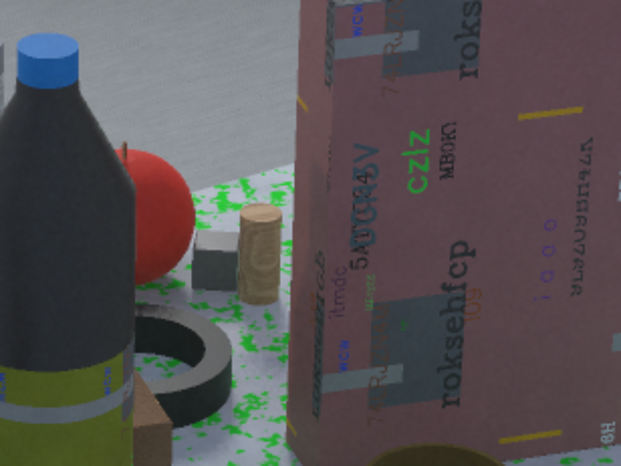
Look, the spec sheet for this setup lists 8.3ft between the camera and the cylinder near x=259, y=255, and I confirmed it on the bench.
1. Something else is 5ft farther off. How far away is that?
Going by the figure you gave, it's 13.3ft.
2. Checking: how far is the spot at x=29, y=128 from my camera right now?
It's 6.9ft away.
